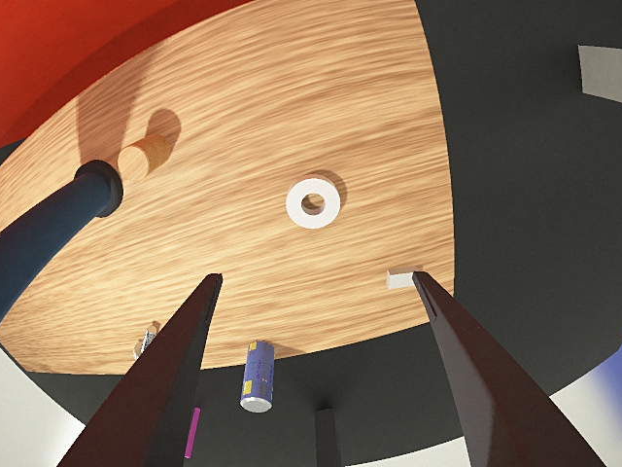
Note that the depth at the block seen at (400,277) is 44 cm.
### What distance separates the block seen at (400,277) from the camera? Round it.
44 cm

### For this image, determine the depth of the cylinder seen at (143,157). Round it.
28 cm

